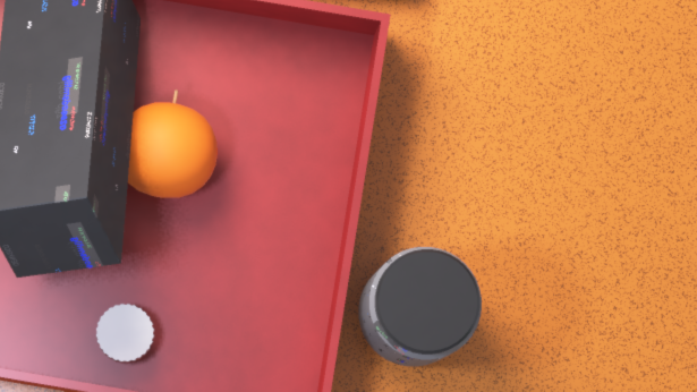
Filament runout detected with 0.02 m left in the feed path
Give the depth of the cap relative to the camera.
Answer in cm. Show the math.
Physical span ≈ 4.1 cm
Edges: (99, 346), (150, 320)
Span in the image = √((150 - 99)² + (346 - 320)²) = 57 px
Focal length ≈ 3260 px
Distance from the camera = focal length × physical span / span in the image = 3260 × 4.1 / 57 = 234.5 cm
